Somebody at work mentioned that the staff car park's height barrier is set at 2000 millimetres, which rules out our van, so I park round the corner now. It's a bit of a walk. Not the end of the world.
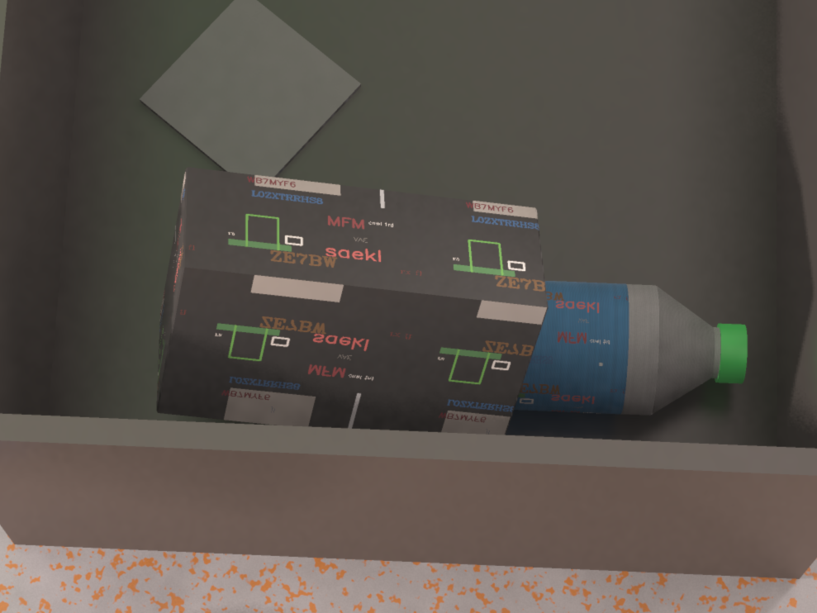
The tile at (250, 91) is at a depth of 1310 millimetres.
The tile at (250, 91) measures 85 millimetres across.
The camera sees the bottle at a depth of 1203 millimetres.
